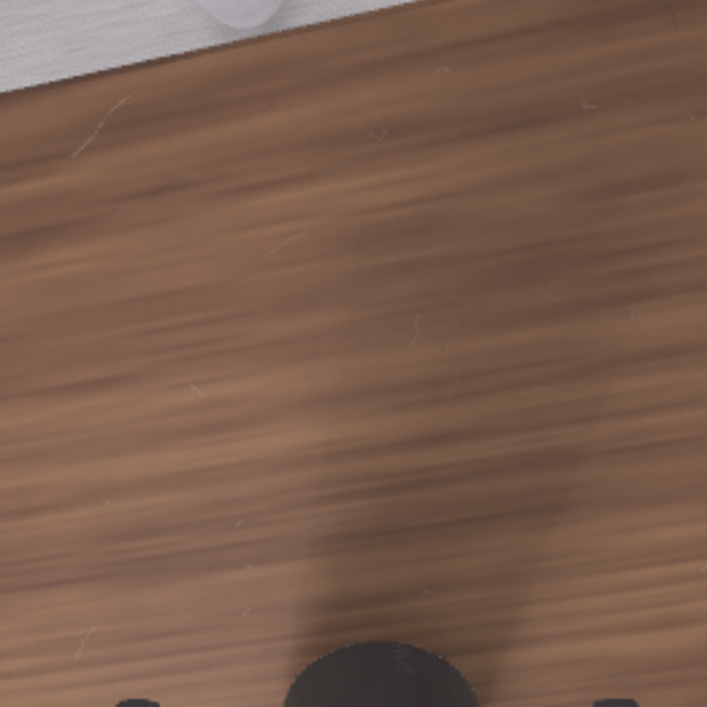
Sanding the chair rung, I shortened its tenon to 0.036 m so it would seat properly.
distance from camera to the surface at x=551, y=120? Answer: roughly 0.208 m
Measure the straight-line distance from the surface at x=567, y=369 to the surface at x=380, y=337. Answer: roughly 0.053 m
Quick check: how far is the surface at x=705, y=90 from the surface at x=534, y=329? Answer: roughly 0.068 m
